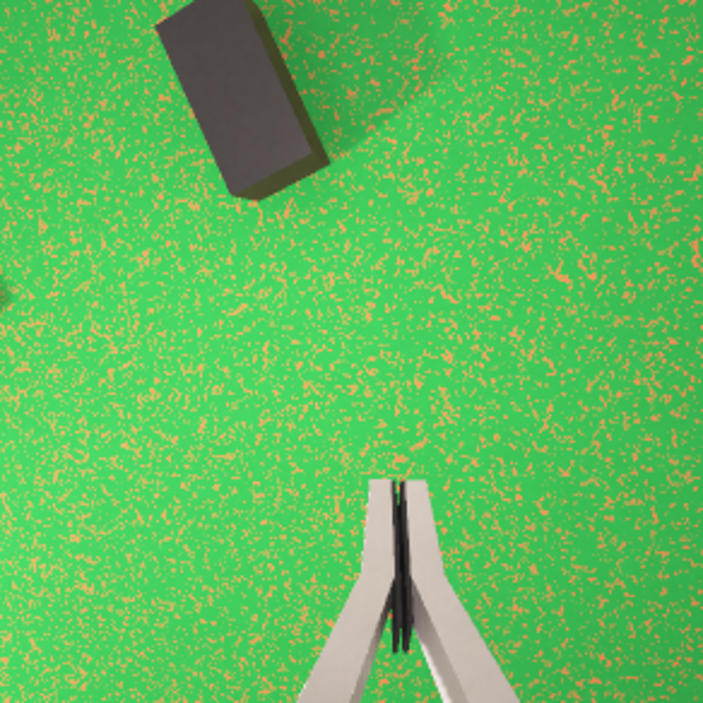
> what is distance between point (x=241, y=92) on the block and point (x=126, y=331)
Around 5.1 inches.
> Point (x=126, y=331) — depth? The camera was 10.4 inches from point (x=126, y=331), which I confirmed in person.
10.4 inches.
